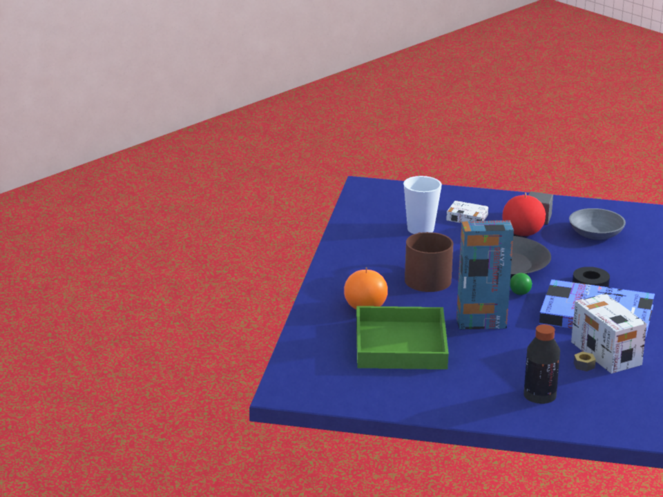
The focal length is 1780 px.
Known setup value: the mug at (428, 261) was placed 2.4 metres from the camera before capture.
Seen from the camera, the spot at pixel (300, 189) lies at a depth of 4.13 metres.
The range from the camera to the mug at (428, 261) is 2.4 metres.
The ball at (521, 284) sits 2.4 metres from the camera.
